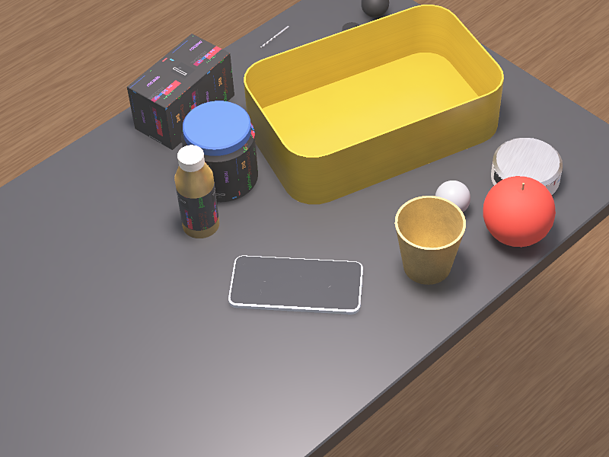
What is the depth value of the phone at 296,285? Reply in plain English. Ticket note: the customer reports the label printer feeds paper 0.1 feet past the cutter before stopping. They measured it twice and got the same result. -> The depth is 4.6 feet.
